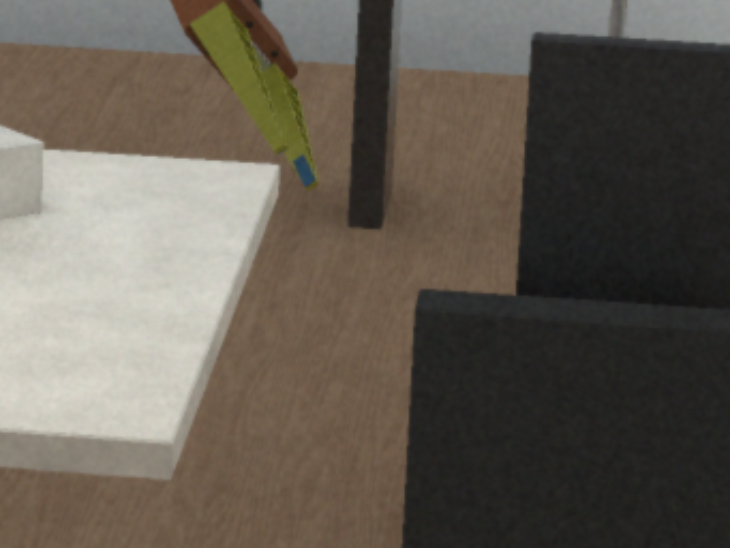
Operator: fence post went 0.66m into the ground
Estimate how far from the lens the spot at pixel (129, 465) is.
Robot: 2.71m
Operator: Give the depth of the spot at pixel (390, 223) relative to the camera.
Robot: 6.68m
